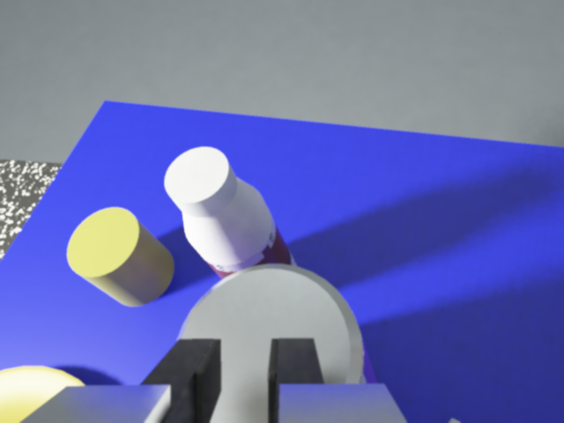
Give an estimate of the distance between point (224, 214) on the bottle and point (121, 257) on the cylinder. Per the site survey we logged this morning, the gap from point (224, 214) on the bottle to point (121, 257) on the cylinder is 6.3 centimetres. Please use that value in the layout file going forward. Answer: 6.3 centimetres
